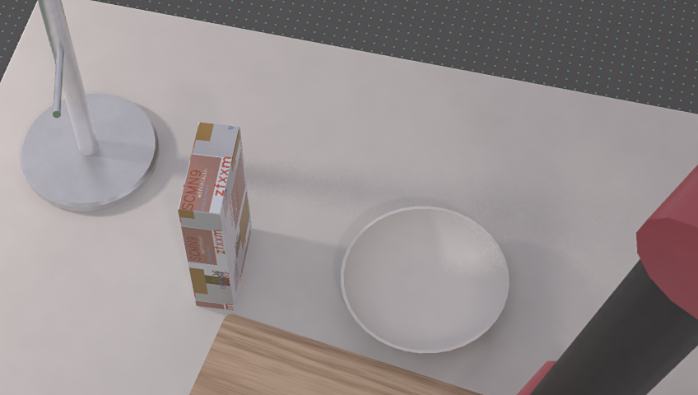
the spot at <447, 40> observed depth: 2.65 meters
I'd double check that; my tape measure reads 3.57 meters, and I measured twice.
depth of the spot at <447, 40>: 3.57 meters
